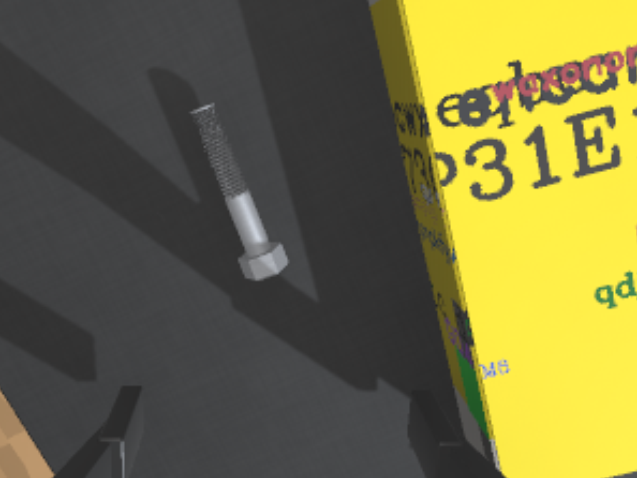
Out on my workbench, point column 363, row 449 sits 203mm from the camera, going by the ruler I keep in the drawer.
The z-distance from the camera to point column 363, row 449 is 203mm.
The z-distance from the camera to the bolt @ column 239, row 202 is 166mm.
